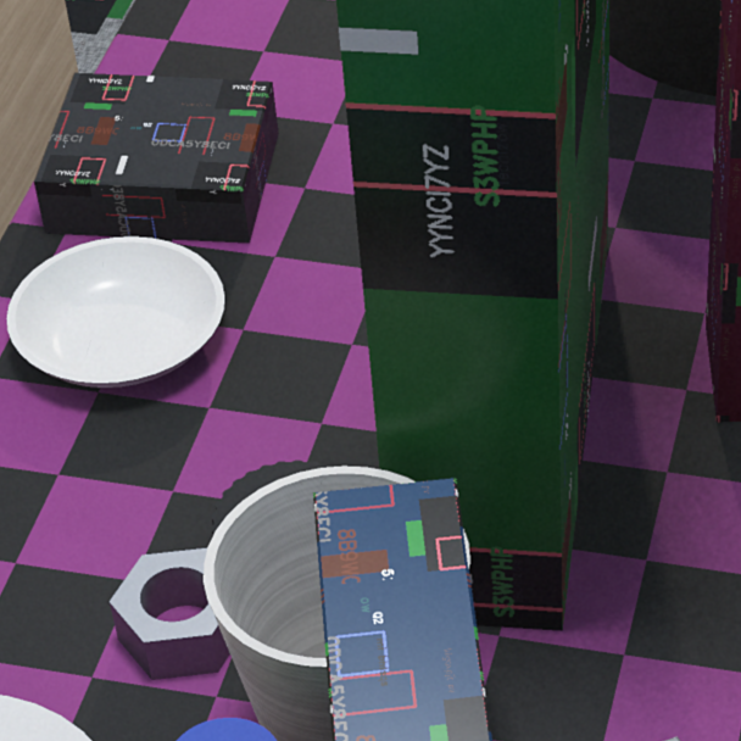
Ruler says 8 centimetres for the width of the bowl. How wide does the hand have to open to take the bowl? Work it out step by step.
Real size ≈ 8.0 cm (given)
So the width is 8.0 cm.
